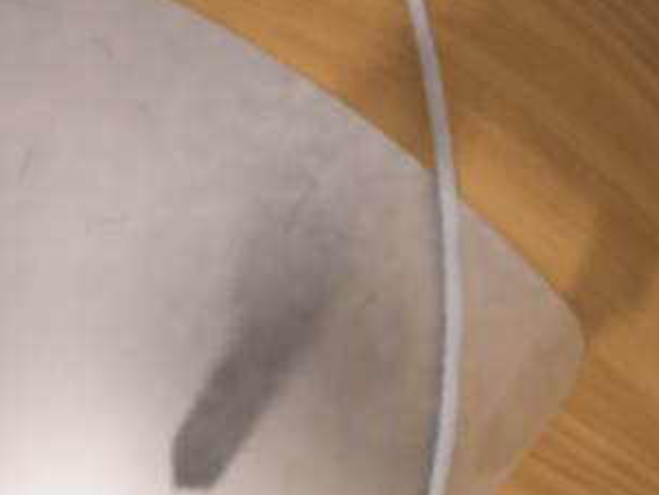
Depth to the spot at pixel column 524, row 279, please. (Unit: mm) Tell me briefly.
About 119 mm from the camera.
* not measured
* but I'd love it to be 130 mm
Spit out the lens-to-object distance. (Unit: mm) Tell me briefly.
Depth: 119 mm.
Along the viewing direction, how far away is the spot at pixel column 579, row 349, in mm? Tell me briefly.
121 mm from the camera.
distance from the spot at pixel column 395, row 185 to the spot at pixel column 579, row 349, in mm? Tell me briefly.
I'd say 70 mm.
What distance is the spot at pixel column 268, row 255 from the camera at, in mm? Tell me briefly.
It's 107 mm away.
